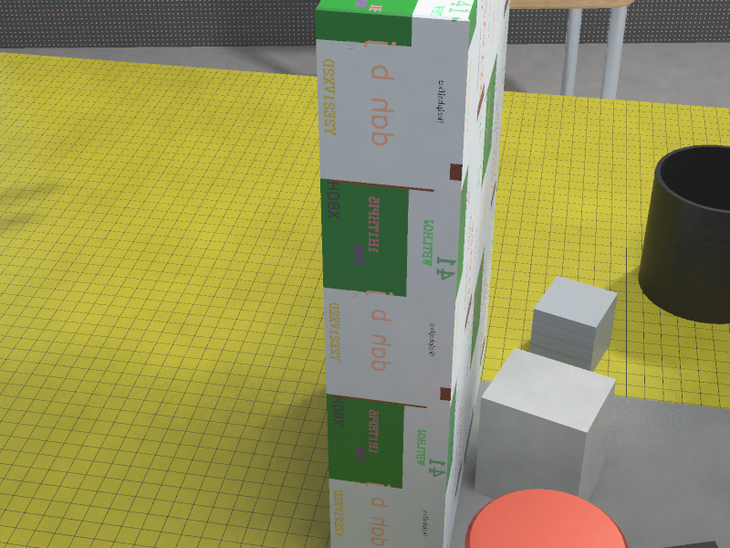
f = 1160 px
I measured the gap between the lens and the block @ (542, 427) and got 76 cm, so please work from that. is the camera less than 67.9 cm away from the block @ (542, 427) No.
